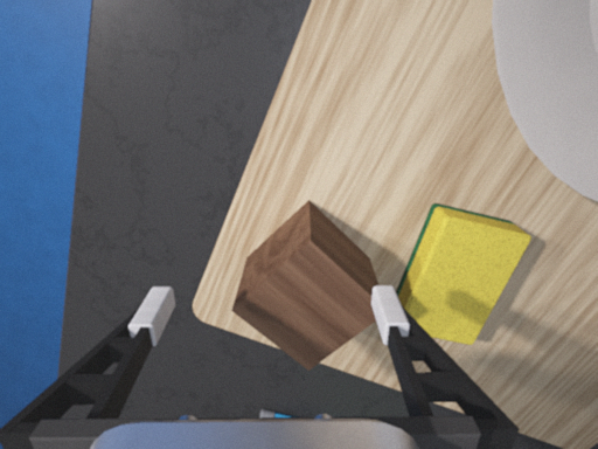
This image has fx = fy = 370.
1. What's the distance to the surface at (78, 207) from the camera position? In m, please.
0.24 meters
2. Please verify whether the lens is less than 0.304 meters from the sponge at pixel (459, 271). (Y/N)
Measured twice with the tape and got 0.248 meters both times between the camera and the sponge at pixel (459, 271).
Y
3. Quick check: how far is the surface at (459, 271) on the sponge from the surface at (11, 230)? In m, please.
1.325 meters
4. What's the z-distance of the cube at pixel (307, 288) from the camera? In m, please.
0.21 meters
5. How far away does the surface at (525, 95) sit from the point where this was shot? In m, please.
0.209 meters
